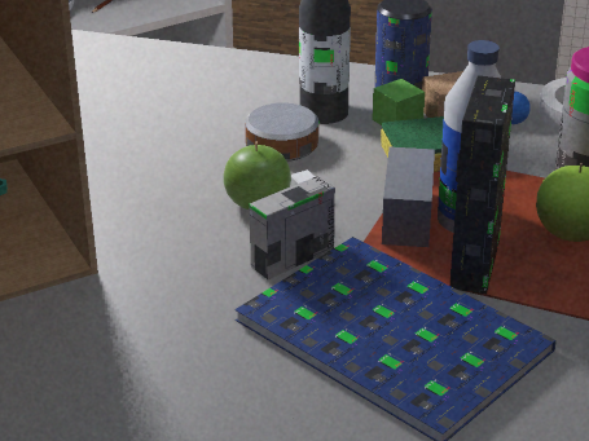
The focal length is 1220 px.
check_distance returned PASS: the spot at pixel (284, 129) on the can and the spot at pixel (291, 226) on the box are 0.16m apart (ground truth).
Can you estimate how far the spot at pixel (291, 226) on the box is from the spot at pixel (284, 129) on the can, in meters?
0.16
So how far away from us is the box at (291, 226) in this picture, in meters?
0.852
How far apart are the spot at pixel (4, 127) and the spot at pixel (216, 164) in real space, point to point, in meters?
0.224
